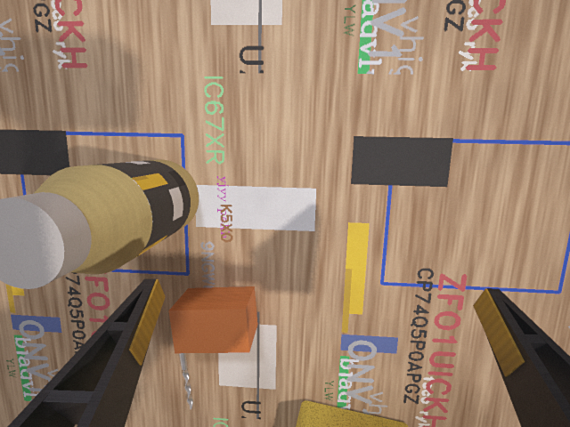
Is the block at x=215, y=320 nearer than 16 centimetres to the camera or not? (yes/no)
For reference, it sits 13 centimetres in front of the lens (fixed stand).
yes
